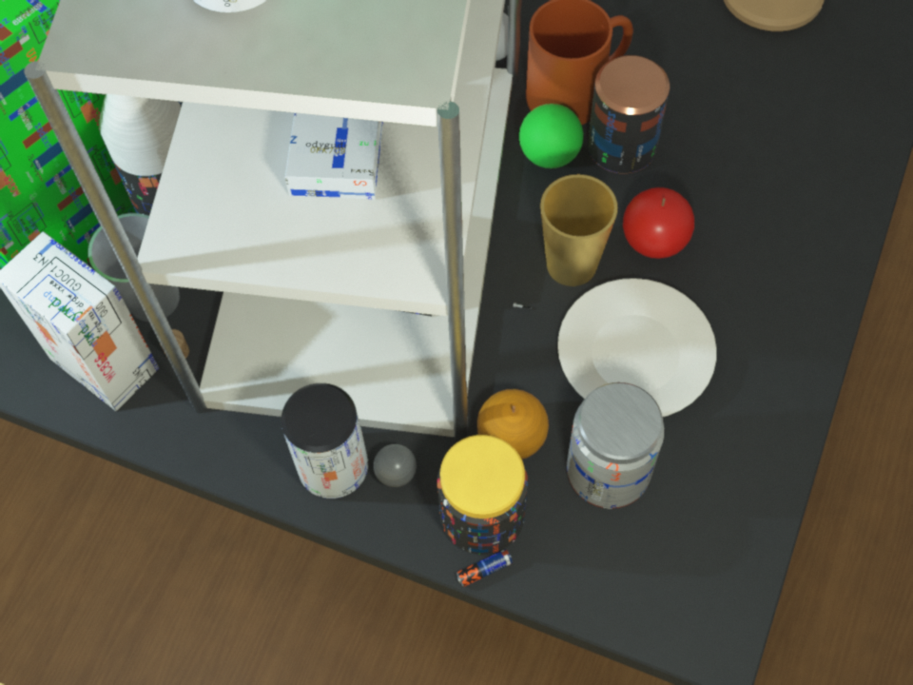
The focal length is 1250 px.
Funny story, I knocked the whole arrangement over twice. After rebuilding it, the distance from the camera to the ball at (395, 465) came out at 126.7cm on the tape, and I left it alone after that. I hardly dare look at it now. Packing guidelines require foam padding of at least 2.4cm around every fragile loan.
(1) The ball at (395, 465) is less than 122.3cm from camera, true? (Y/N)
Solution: N
